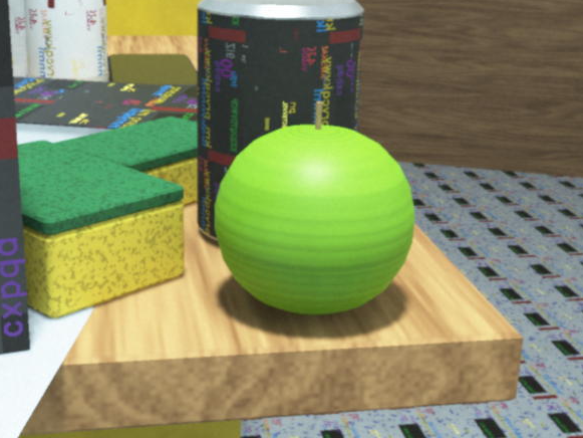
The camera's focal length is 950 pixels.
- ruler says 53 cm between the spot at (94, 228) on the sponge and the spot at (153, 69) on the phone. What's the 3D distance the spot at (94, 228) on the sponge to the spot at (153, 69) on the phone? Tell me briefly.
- The stated value is 53 cm.
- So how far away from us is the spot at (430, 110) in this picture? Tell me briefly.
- Depth: 406 cm.
